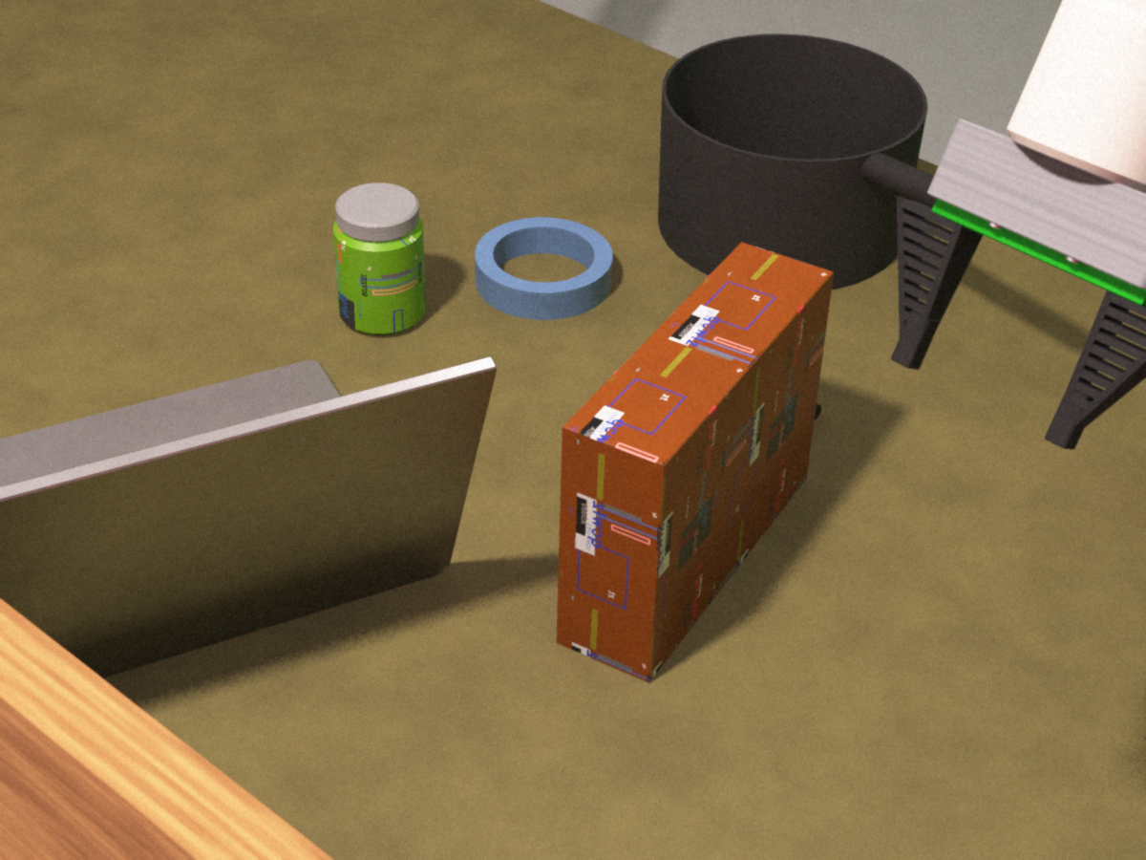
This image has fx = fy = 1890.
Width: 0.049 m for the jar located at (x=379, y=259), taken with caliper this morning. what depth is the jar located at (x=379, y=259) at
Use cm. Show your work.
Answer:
Physical size ~ 4.9 cm (your figure)
Opposite edges: (335, 260), (423, 257)
Apparent size = sqrt((423 - 335)**2 + (260 - 257)**2) = 88 px
Distance = focal length * physical size / apparent size = 1890 * 4.9 / 88 = 105.2 cm
